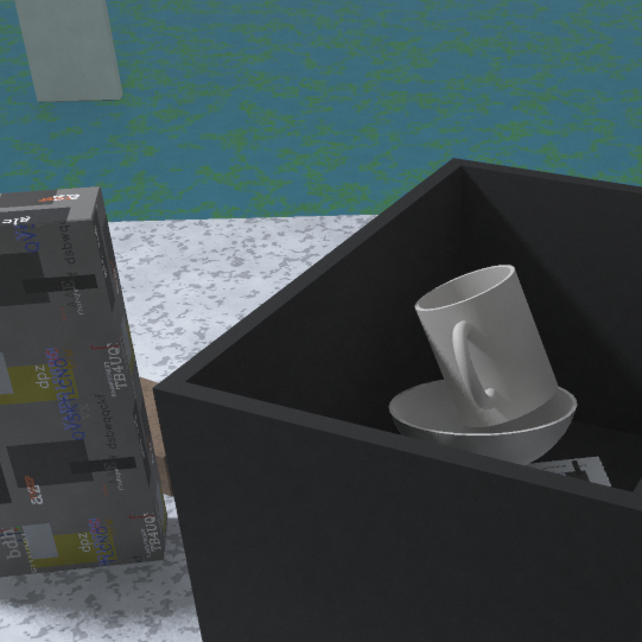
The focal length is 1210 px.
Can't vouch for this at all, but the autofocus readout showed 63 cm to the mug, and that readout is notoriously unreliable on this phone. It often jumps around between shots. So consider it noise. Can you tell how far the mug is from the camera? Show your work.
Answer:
Physical span ≈ 7.3 cm
Opposite edges: (440, 366), (535, 328)
Span in pixels = √((535 − 440)² + (366 − 328)²) = 102 px
Depth = focal length × physical span ÷ span in pixels = 1210 × 7.3 ÷ 102 = 86.6 cm
